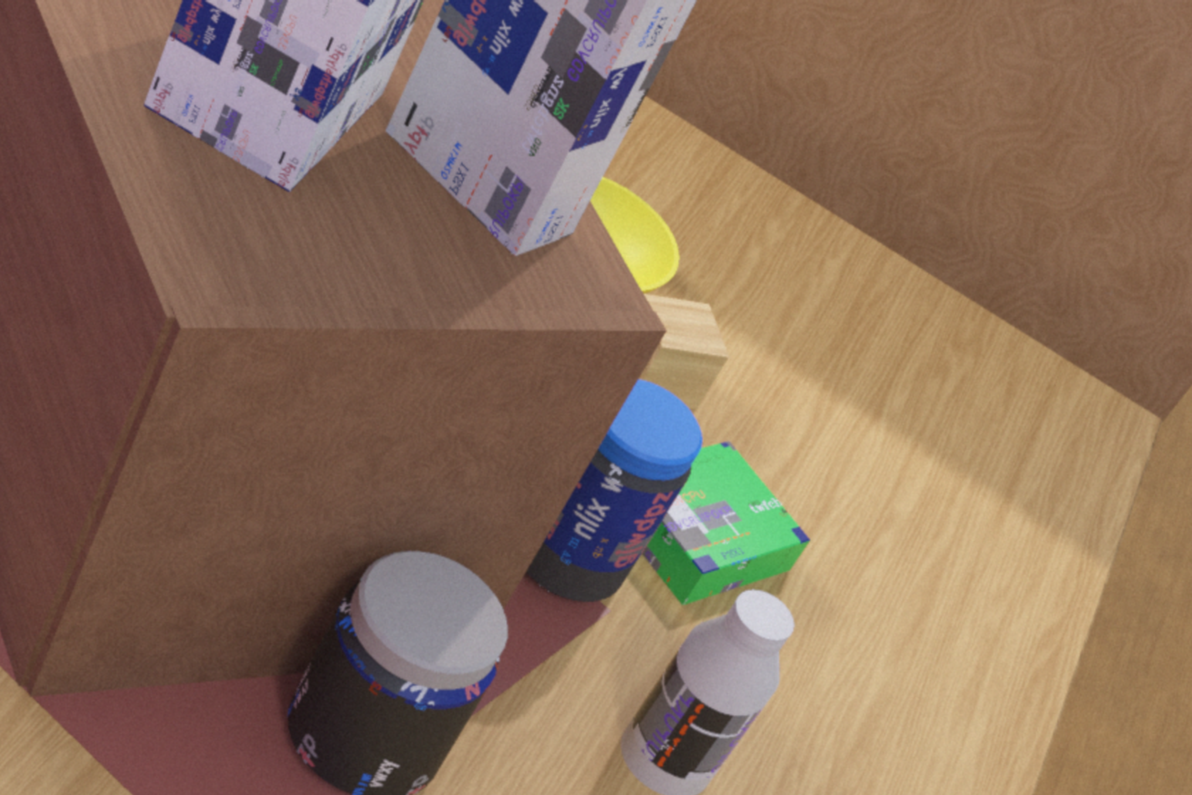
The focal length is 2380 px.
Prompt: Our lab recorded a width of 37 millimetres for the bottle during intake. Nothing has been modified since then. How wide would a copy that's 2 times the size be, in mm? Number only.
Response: 74

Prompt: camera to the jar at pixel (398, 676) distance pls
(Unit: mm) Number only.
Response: 794

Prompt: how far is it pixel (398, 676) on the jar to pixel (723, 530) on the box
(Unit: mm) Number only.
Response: 231

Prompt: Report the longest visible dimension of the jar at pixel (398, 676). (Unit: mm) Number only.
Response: 89

